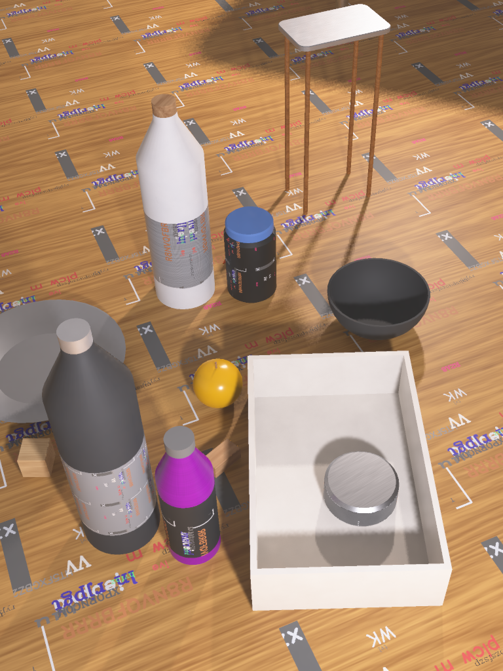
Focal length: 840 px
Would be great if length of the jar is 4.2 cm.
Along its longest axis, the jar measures 13.7 cm.
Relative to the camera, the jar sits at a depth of 115.1 cm.
